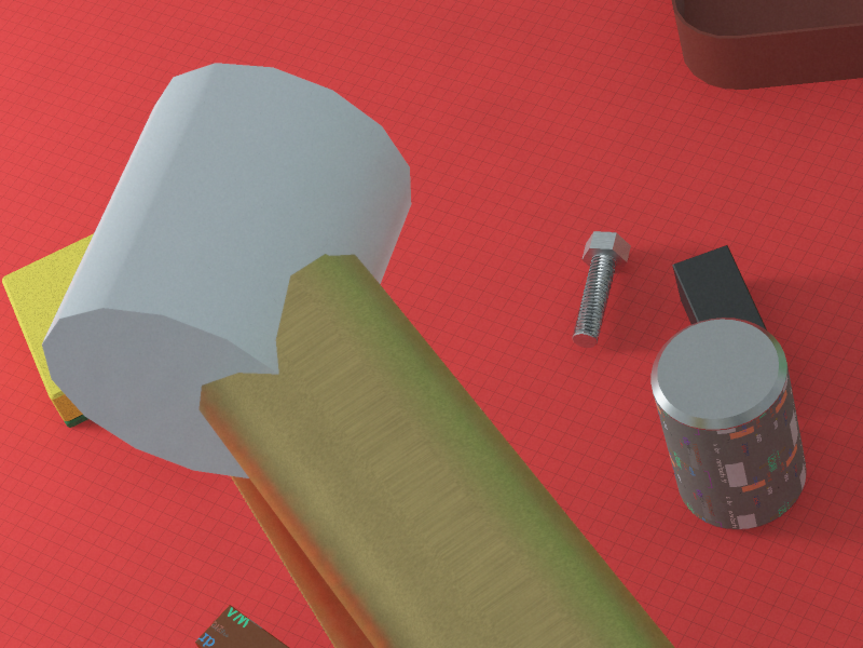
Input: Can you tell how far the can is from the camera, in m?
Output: 1.3
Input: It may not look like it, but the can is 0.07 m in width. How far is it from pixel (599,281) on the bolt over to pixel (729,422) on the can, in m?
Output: 0.21
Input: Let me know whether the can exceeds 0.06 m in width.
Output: yes
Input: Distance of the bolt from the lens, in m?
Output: 1.45
